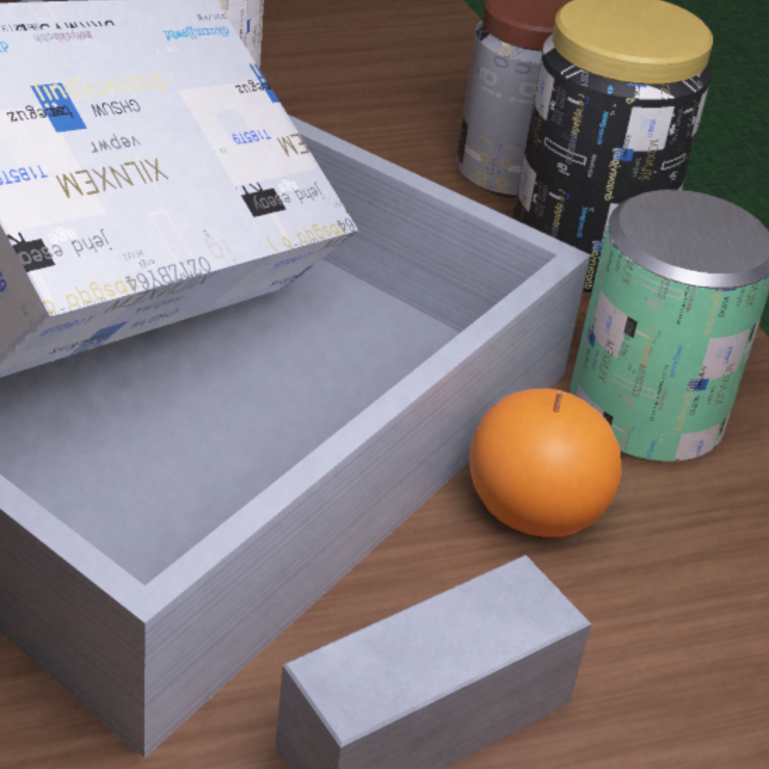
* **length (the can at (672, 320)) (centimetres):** 13
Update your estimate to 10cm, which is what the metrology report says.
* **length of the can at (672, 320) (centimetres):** 10
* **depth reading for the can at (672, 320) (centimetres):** 47
